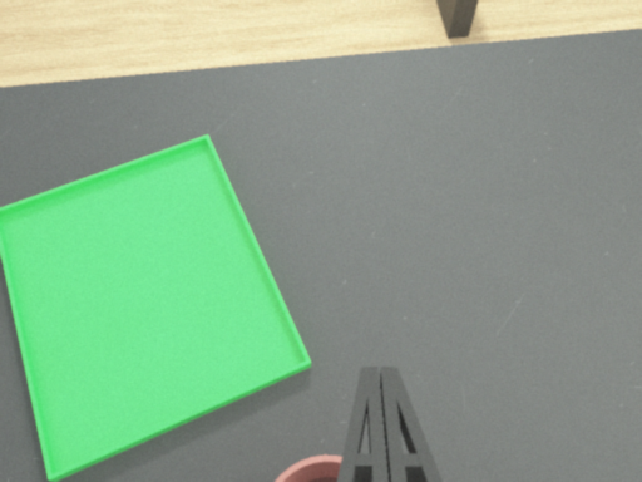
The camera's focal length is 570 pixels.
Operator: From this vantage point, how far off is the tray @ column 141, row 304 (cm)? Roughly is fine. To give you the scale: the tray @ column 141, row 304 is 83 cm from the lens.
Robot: The answer is 83 cm.
